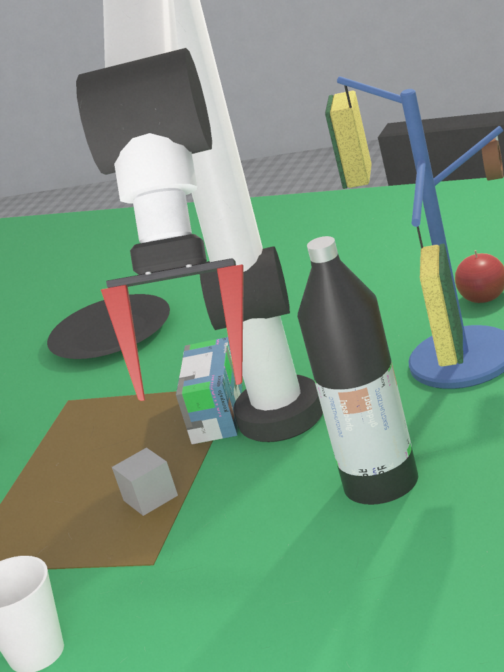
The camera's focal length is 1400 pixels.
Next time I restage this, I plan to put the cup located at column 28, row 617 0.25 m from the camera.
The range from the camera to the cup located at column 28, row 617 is 1.43 m.
